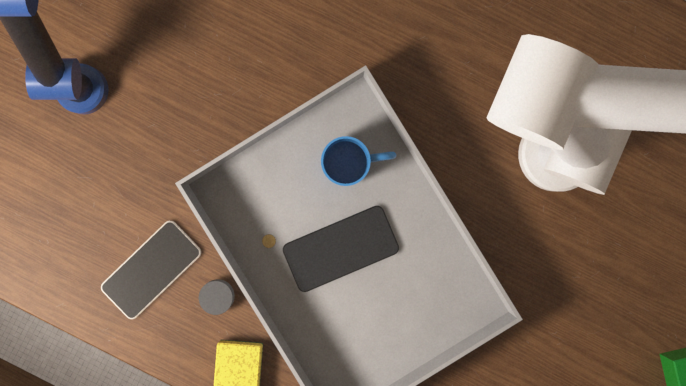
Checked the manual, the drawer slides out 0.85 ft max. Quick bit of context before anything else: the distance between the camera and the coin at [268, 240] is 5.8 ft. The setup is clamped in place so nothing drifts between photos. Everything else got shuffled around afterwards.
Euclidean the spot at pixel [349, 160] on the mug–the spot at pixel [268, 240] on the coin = 0.6 ft.
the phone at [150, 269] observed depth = 5.8 ft.
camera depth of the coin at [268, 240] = 5.8 ft.
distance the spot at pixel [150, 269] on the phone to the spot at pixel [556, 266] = 2.3 ft.
